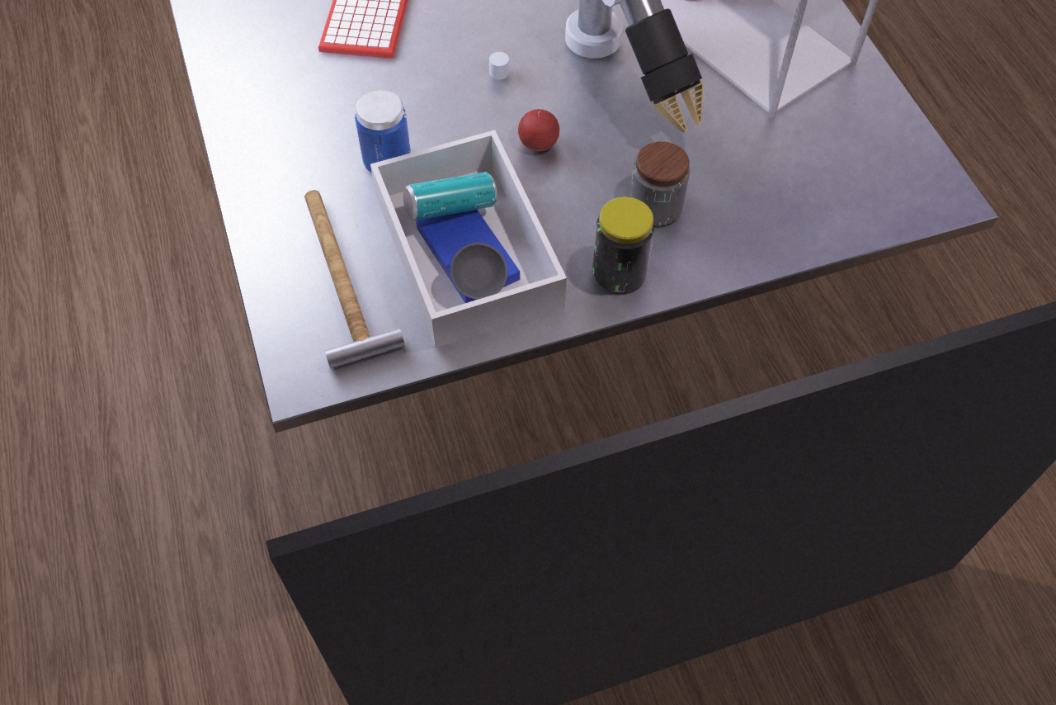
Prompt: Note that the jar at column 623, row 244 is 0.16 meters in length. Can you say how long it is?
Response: 0.16 meters

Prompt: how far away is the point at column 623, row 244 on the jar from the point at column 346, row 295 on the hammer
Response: about 0.46 meters

